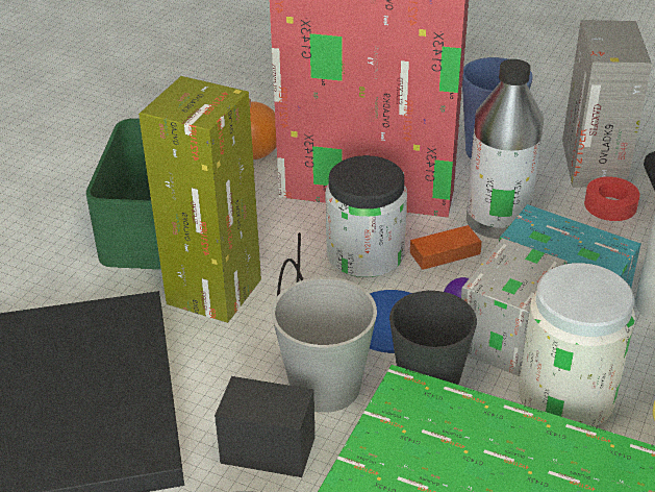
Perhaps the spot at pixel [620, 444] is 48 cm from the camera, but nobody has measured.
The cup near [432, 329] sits 95 cm from the camera.
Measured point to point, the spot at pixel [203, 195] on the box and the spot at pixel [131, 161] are 28 cm apart.
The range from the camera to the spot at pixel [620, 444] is 83 cm.
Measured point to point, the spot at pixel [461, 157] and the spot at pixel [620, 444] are 50 cm apart.
